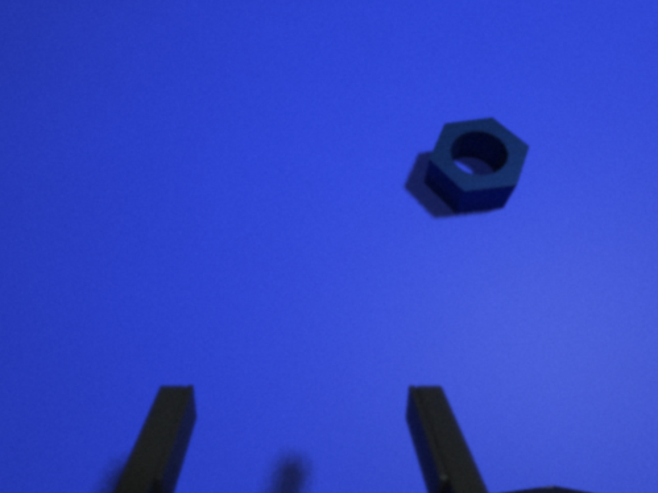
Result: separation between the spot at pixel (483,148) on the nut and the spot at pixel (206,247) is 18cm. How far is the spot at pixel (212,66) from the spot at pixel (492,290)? around 26.2cm
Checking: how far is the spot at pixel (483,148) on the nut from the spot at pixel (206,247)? 18cm
